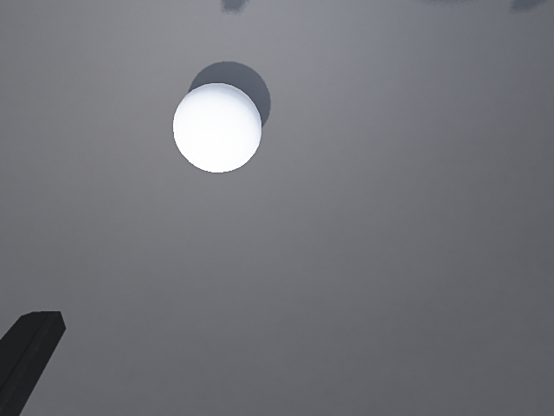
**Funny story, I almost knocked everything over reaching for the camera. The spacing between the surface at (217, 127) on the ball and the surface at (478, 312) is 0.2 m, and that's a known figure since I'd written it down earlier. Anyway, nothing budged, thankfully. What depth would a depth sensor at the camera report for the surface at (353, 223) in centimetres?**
24.7

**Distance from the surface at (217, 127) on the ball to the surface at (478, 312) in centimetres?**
20

